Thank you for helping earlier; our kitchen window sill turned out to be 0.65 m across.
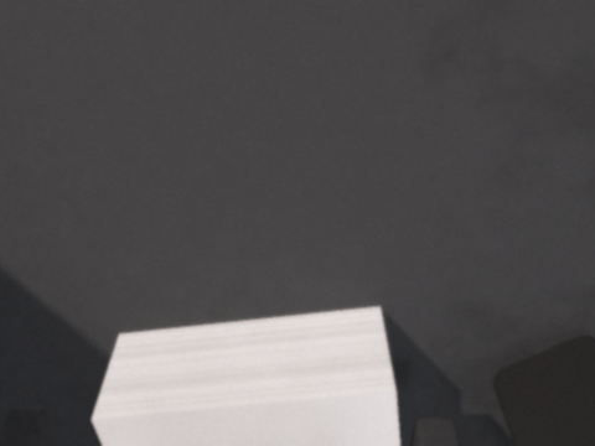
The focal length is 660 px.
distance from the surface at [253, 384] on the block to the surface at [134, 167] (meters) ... 0.05
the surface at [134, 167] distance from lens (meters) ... 0.13
